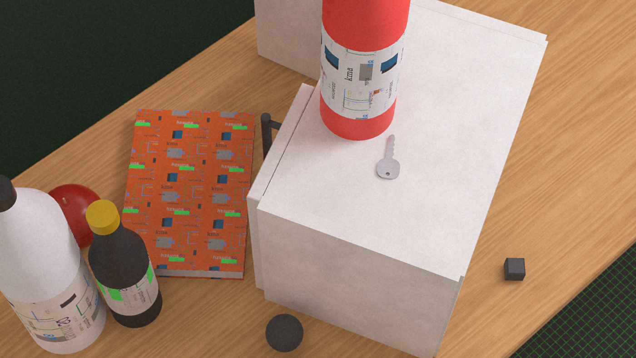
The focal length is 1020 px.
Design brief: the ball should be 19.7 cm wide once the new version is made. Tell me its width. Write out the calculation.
Depth ≈ 112.0 cm
Edges: (270, 346), (297, 319)
Apparent size = √((297 - 270)² + (346 - 319)²) = 38 px
True size = depth × apparent size / focal length = 112.0 × 38 / 1020 = 4.2 cm
